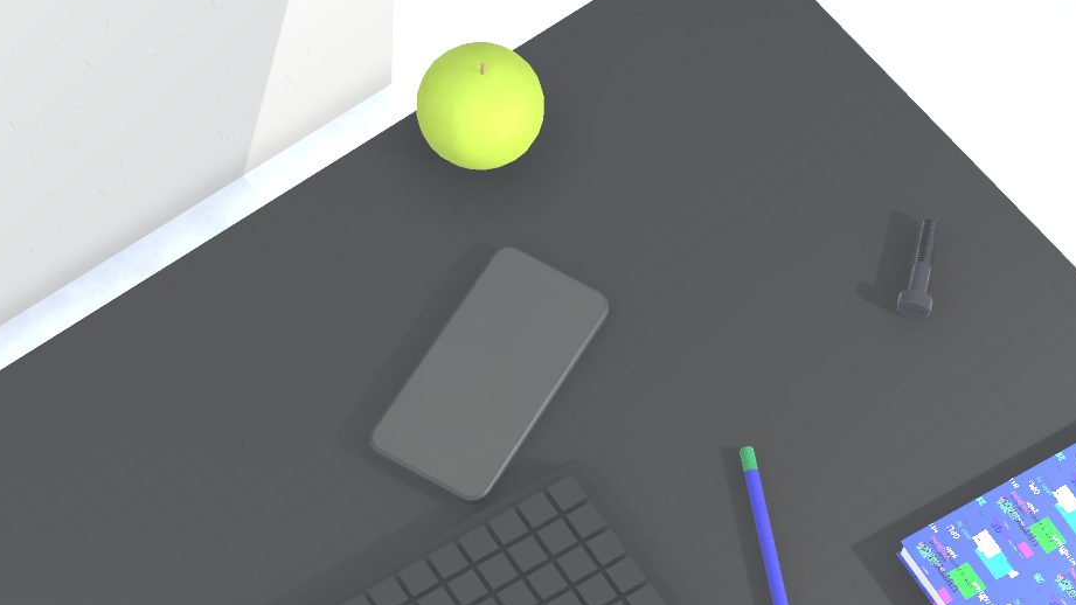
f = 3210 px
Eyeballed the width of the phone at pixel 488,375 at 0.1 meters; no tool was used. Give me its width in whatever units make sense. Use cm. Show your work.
Distance ≈ 177.3 cm
Edge pixels: (435, 338), (543, 410)
Size in pixels = √((543 − 435)² + (410 − 338)²) = 130 px
True size = distance × size in pixels ÷ focal length = 177.3 × 130 ÷ 3210 = 7.2 cm
